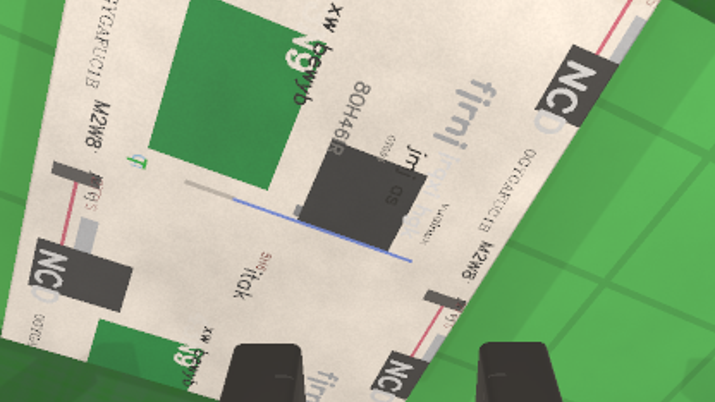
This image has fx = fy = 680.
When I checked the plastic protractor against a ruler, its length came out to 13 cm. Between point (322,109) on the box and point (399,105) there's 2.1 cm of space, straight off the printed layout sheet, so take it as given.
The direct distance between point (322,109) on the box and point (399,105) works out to 2.1 cm.
